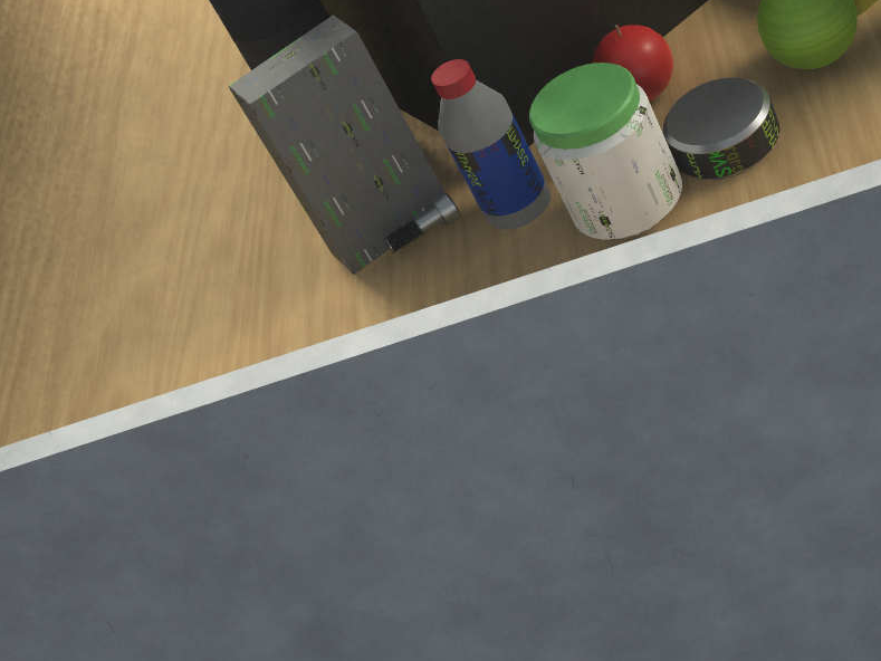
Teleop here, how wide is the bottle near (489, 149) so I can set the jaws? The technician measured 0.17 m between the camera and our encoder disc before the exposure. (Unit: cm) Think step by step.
Depth ≈ 141.0 cm
Opposite edges: (454, 159), (518, 127)
Span in the image = √((518 - 454)² + (159 - 127)²) = 72 px
Focal length ≈ 1880 px
True span = depth · span in the image / focal length = 141.0 · 72 / 1880 = 5.4 cm
